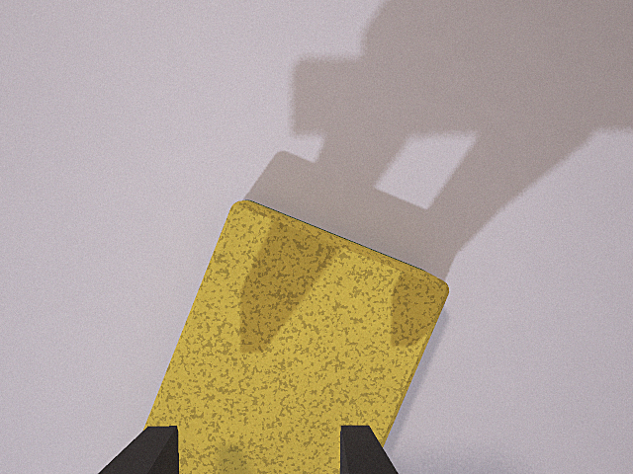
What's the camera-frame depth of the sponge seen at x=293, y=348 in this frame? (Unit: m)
0.141 m
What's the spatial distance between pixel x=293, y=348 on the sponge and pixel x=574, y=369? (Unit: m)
0.107 m
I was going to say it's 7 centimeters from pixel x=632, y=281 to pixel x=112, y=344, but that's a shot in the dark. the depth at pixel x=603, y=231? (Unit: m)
0.17 m
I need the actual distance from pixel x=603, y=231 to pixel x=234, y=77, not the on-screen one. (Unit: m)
0.14 m
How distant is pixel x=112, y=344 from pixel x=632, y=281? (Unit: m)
0.186 m
